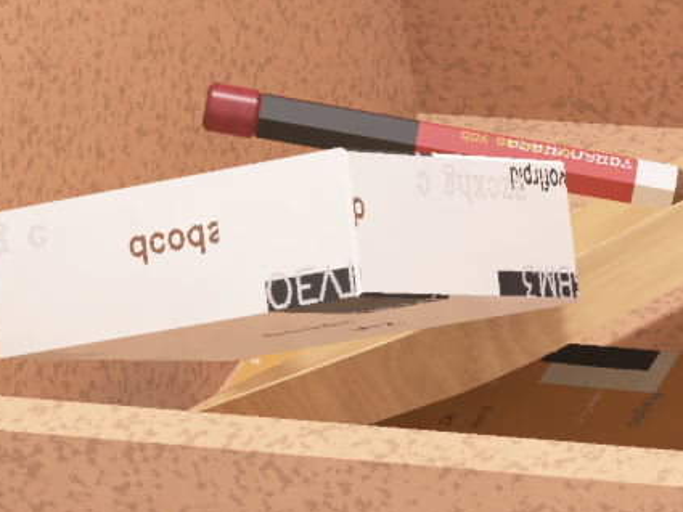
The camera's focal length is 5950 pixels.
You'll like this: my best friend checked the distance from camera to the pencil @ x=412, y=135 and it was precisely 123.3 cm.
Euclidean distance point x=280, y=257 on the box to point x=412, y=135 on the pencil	18.6 cm
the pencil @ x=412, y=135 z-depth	123.3 cm
